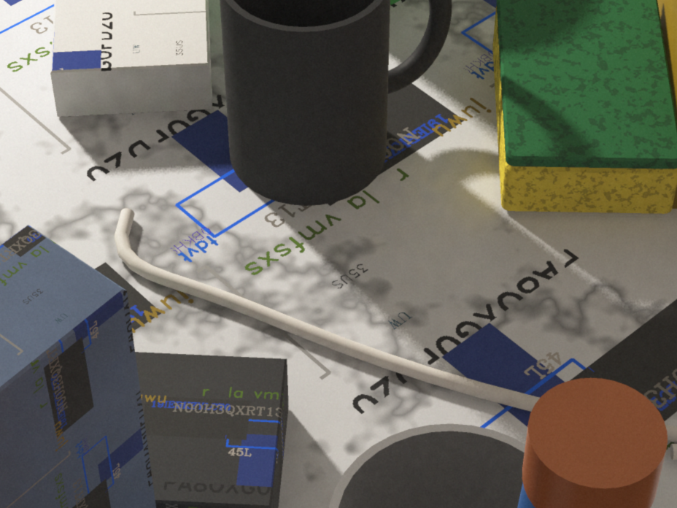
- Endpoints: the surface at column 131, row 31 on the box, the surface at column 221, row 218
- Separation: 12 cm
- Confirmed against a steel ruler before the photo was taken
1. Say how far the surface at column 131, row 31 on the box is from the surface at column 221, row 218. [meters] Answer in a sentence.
The segment joining the surface at column 131, row 31 on the box and the surface at column 221, row 218 has a length of 0.12 m.
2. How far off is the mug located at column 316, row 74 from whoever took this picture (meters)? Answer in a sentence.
The mug located at column 316, row 74 sits 0.79 m from the camera.
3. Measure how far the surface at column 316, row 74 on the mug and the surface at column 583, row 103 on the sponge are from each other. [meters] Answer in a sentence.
The Euclidean distance from the surface at column 316, row 74 on the mug to the surface at column 583, row 103 on the sponge measures 0.142 m.
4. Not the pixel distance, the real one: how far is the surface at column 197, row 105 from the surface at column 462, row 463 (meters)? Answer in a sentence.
A straight line from the surface at column 197, row 105 to the surface at column 462, row 463 would be 0.316 m long.
